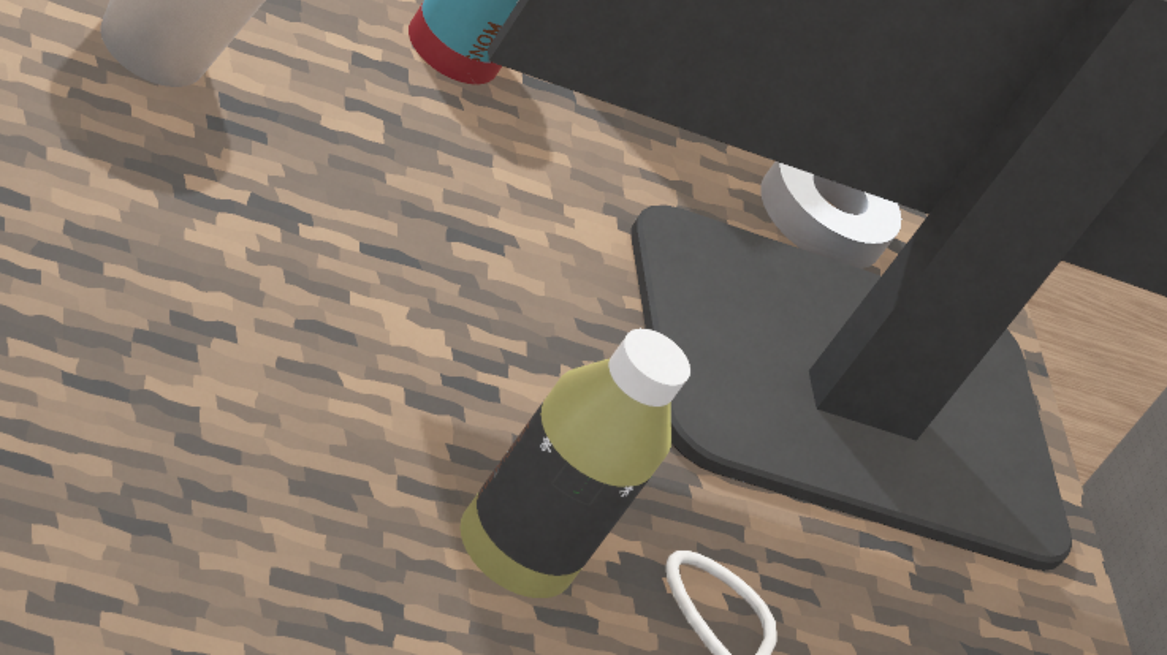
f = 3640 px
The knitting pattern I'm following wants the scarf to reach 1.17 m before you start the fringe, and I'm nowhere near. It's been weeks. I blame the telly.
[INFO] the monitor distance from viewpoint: 1.58 m.
